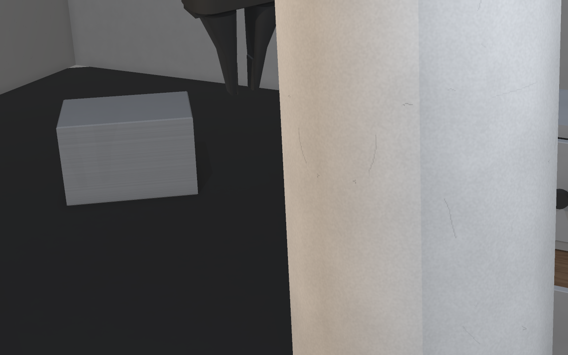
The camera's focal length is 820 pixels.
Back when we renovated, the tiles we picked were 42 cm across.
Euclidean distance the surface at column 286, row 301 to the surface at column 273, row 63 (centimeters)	198.4
